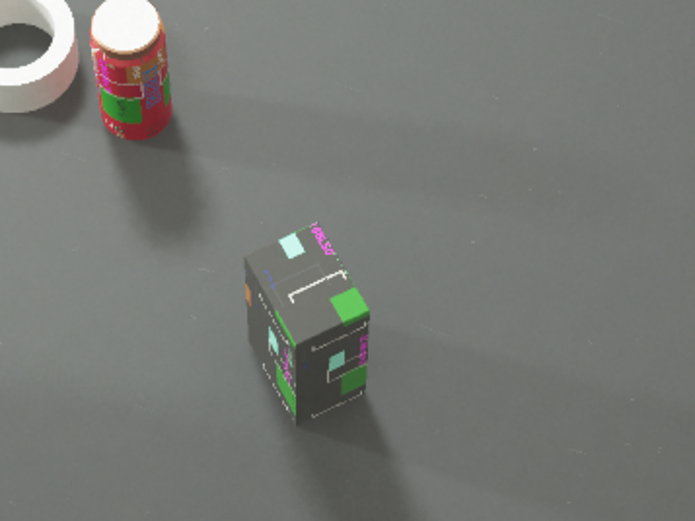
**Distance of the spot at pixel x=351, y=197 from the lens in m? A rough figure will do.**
2.2m

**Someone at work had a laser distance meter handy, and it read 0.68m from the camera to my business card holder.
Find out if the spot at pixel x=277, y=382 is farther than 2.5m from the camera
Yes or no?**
no

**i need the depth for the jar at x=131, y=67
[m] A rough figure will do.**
2.1m

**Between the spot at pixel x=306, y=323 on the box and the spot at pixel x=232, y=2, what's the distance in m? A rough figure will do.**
0.4m

